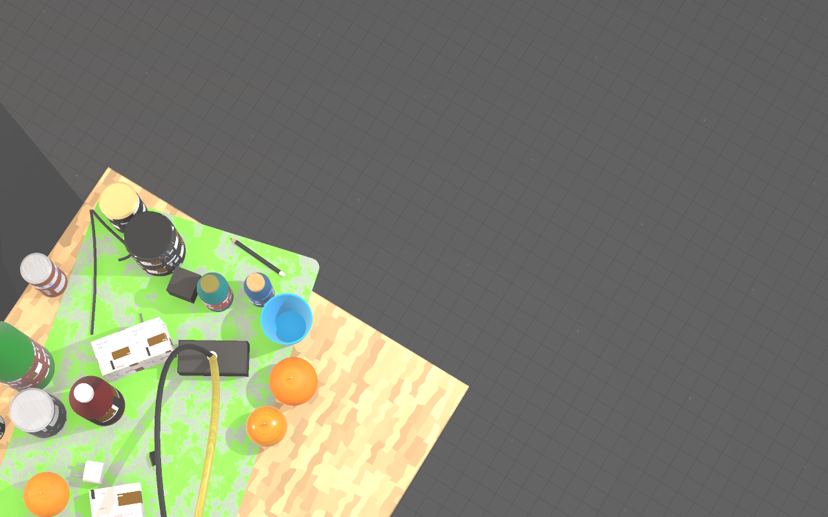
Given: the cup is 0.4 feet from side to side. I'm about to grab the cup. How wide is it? 0.4 feet
